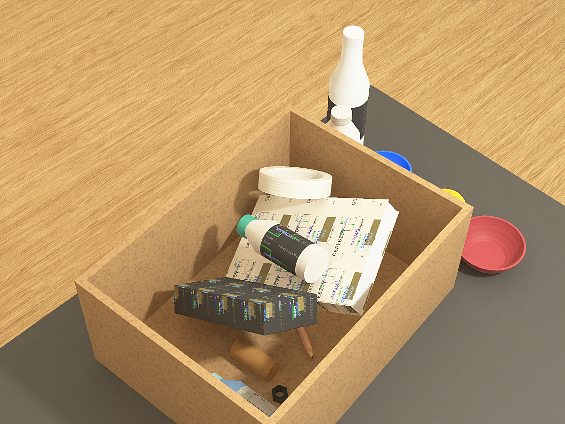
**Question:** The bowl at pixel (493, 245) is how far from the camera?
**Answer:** 132.9 centimeters.

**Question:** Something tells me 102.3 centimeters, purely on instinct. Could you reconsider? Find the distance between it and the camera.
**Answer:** 132.9 centimeters.

